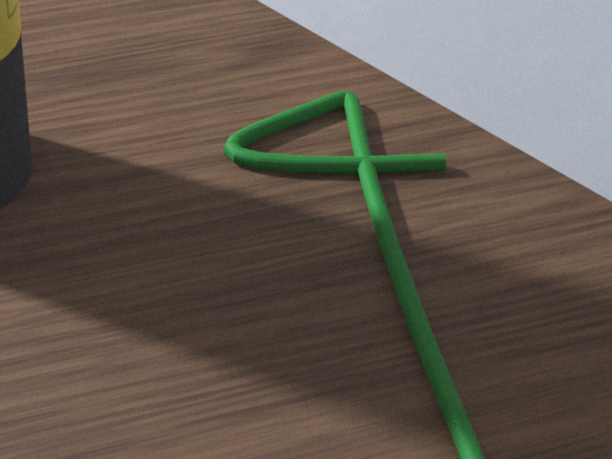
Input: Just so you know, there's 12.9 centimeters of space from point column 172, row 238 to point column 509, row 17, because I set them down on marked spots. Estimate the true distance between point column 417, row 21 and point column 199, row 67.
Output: 8 centimeters
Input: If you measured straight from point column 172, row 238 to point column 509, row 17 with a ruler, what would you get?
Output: 12.9 centimeters
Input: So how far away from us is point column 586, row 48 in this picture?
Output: 48.1 centimeters
